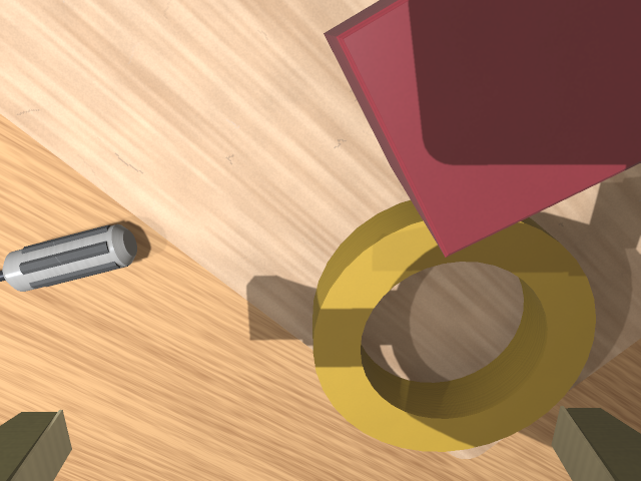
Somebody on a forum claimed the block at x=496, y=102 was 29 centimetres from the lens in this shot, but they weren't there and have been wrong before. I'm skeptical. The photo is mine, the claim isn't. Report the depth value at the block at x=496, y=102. 10 centimetres
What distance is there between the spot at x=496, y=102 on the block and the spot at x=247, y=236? 13 centimetres
